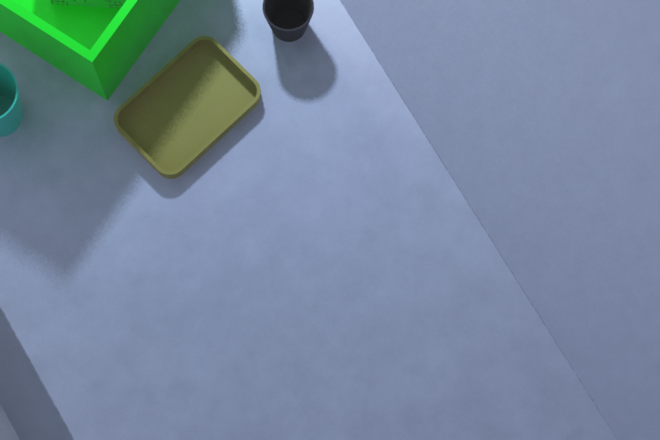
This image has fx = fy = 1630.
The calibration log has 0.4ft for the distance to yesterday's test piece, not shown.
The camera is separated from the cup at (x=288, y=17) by 7.8ft.
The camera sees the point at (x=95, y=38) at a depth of 7.8ft.
